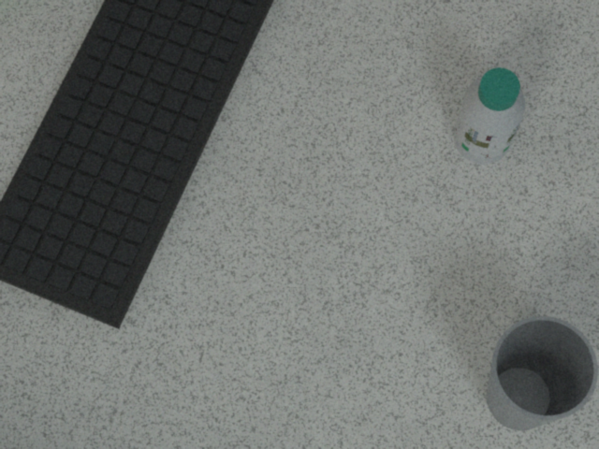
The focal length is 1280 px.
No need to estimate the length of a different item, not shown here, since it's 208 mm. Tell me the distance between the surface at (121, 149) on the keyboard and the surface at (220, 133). 83 mm
